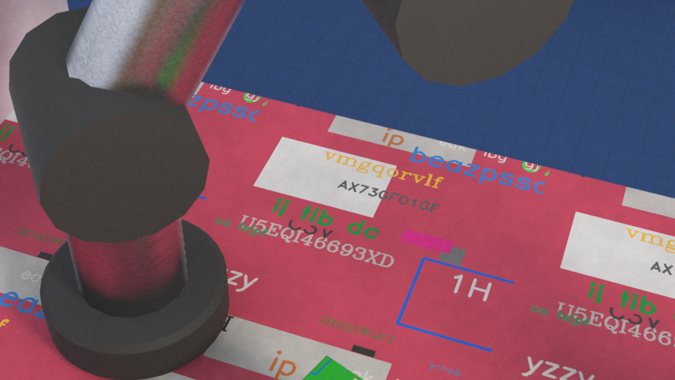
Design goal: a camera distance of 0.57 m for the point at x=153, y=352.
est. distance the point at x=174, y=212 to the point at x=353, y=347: 0.168 m.
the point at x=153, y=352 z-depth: 0.652 m.
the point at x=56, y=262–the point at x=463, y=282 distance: 0.273 m.
